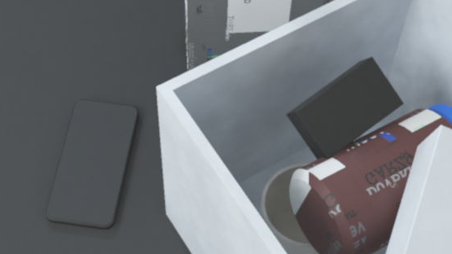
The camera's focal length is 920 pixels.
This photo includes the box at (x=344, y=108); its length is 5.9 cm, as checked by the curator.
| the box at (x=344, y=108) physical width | 3.5 cm |
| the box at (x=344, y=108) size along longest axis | 5.9 cm |
